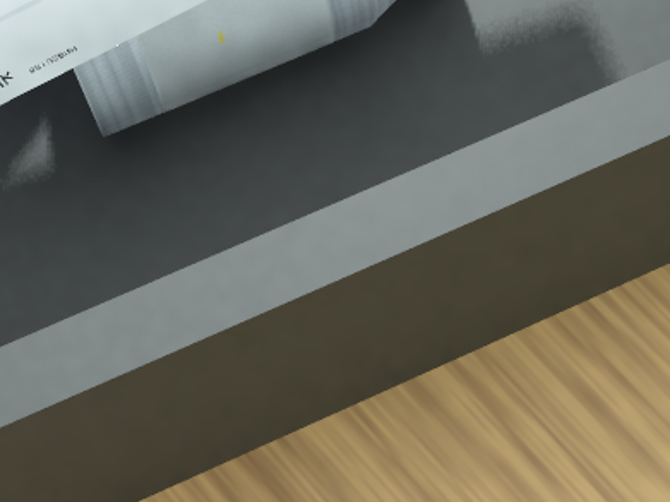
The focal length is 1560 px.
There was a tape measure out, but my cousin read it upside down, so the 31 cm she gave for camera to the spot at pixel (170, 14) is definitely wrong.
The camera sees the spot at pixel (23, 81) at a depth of 29.8 cm.
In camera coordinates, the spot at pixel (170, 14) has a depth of 29.8 cm.
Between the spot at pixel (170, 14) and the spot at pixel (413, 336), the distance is 8 cm.
